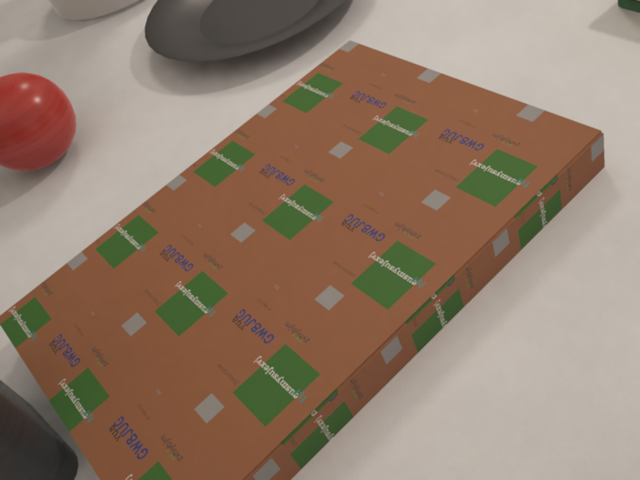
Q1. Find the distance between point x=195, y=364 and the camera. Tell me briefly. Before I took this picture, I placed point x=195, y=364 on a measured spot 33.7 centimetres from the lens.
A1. Depth: 33.7 centimetres.

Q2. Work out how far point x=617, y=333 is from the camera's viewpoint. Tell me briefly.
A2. 30.8 centimetres from the camera.

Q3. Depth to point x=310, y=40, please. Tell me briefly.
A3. 54.9 centimetres from the camera.

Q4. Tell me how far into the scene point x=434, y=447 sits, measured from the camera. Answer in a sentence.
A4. That's 29.9 centimetres.

